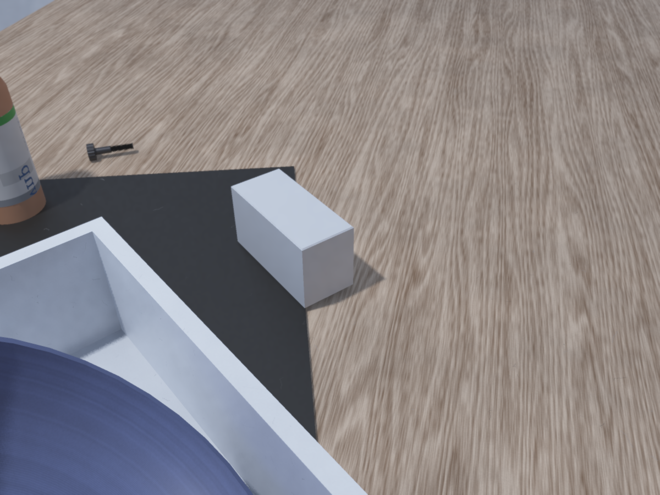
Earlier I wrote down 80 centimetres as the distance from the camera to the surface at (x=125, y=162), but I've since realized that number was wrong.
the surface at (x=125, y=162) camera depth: 54 centimetres
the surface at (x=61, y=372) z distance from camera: 26 centimetres
